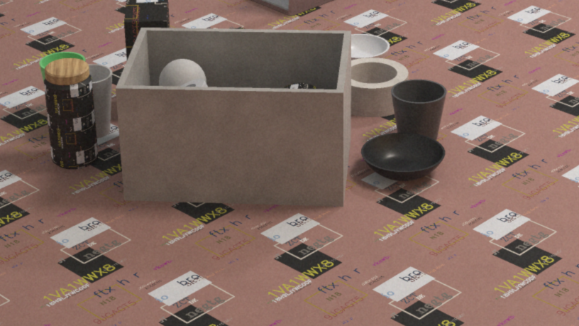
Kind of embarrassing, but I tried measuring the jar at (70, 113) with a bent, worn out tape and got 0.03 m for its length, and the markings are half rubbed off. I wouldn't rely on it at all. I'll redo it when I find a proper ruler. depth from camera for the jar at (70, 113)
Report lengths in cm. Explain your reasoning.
Actual span ≈ 15.7 cm
Endpoints: (65, 58), (75, 168)
Span in the image = √((75 - 65)² + (168 - 58)²) = 110 px
Focal length ≈ 1540 px
Distance from the camera = focal length · actual span / span in the image = 1540 · 15.7 / 110 = 219.8 cm
